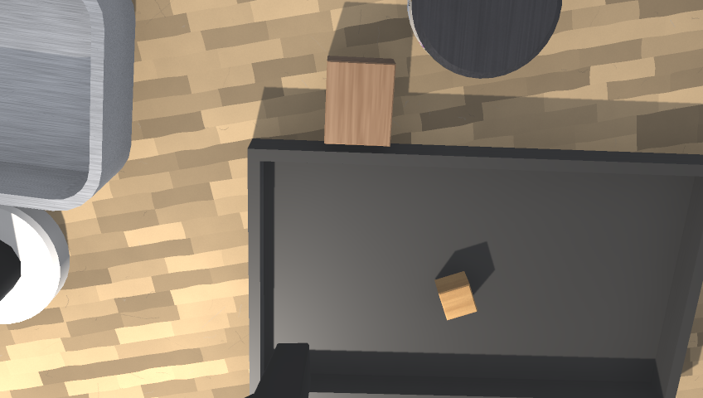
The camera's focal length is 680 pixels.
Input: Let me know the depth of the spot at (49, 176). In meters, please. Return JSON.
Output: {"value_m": 0.422}
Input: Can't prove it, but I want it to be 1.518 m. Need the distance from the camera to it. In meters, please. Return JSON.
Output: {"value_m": 0.422}
